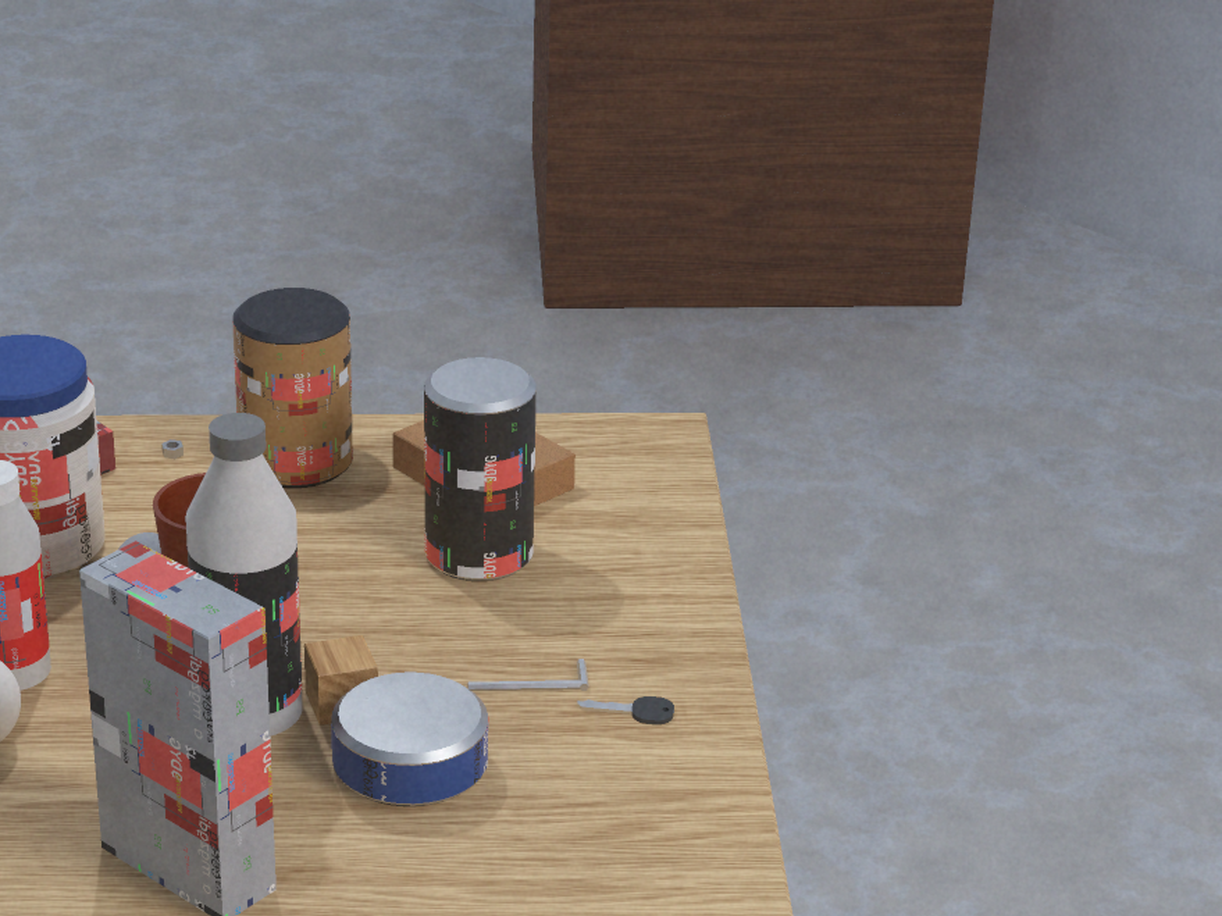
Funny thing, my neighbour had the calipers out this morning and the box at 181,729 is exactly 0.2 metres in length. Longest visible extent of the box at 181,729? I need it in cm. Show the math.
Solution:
Physical size ≈ 20.0 cm (from the question)
Answer: 20.0 cm
